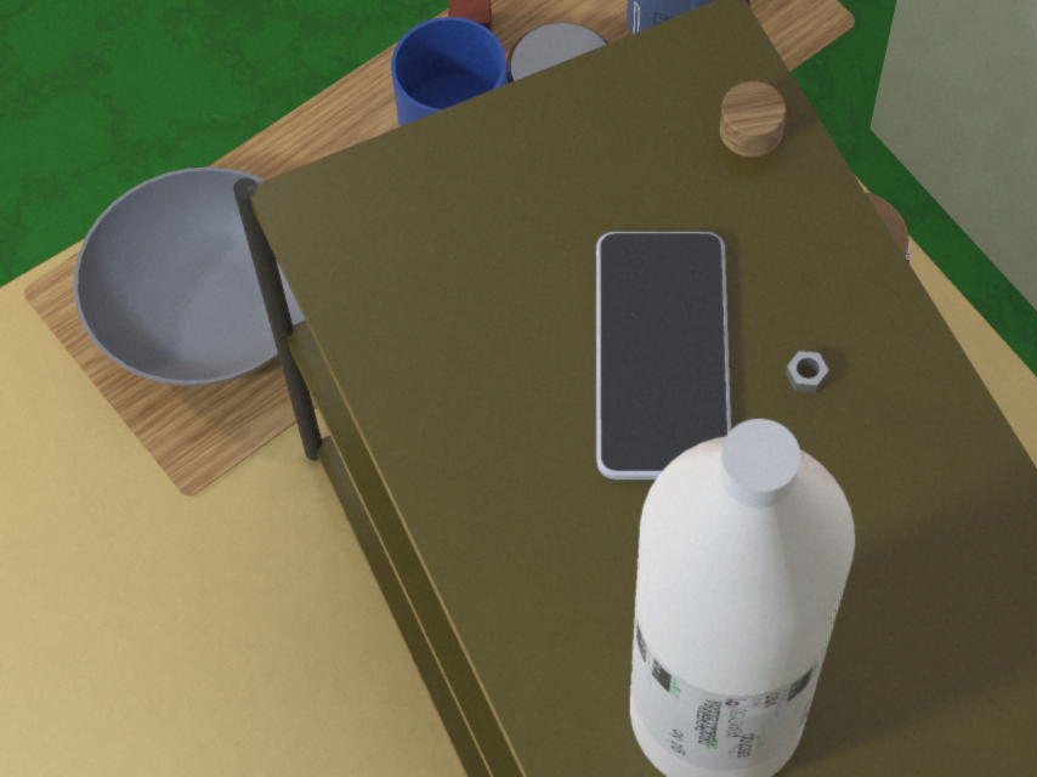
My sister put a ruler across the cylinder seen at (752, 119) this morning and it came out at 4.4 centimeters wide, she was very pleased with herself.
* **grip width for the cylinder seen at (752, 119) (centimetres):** 4.4
